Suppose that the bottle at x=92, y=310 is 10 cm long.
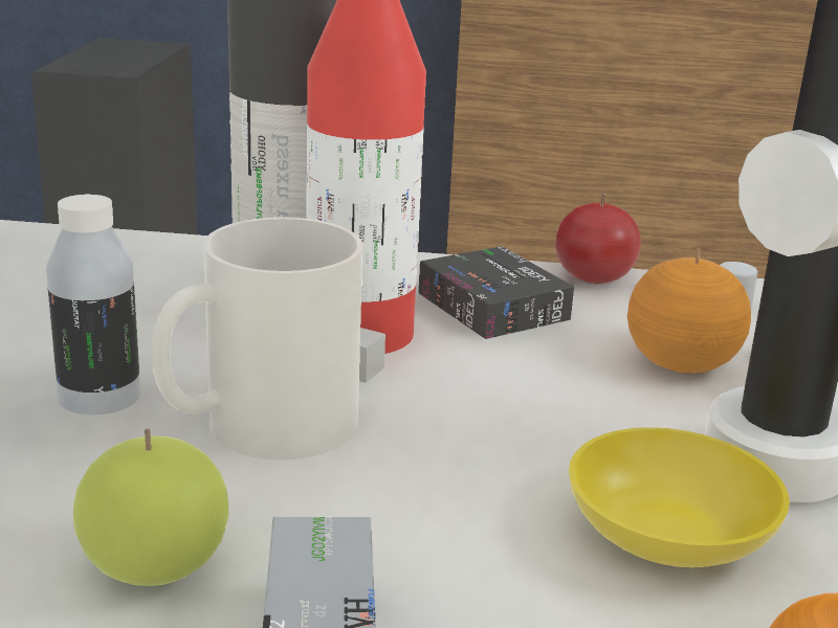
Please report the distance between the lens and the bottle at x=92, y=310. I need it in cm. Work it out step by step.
True span ~ 10.0 cm (your figure)
Edge pixels: (84, 194), (99, 413)
Span in the image = sqrt((99 - 84)**2 + (413 - 194)**2) = 220 px
Focal length ~ 1140 px
Distance from the camera = focal length * true span / span in the image = 1140 * 10.0 / 220 = 51.8 cm
